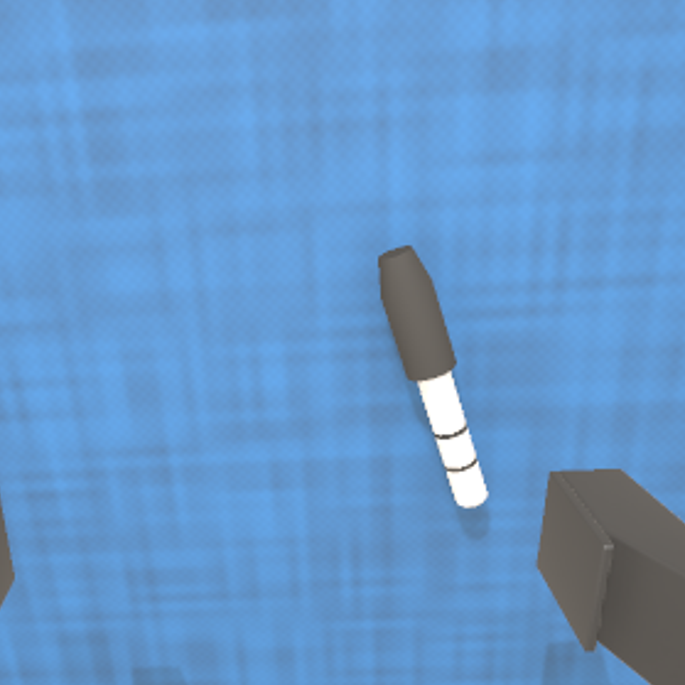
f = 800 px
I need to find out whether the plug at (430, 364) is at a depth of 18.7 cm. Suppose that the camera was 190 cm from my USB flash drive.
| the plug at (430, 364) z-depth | 14.8 cm |
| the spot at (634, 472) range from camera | 16.6 cm |
